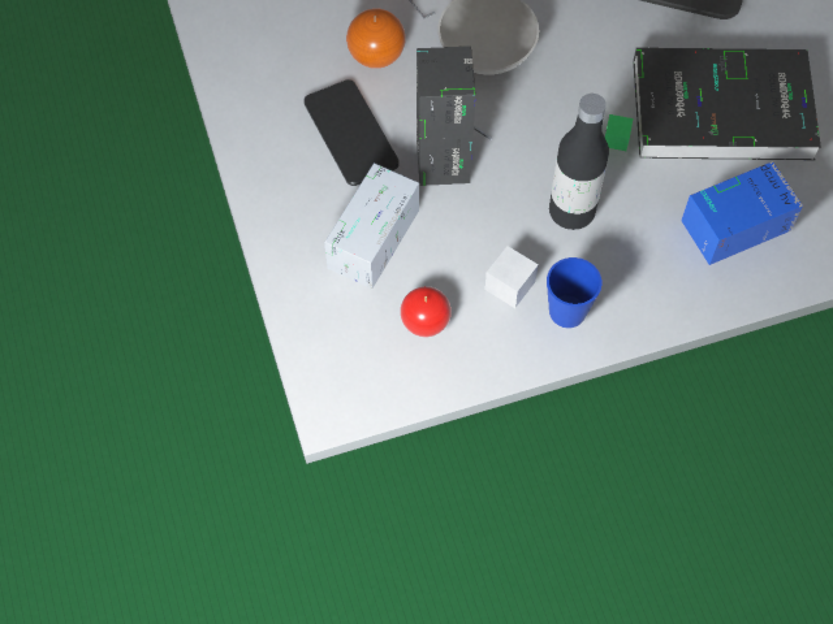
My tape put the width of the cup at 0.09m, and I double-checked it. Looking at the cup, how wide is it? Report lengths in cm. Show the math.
Actual size = 9.0 cm (given)
So the width is 9.0 cm.
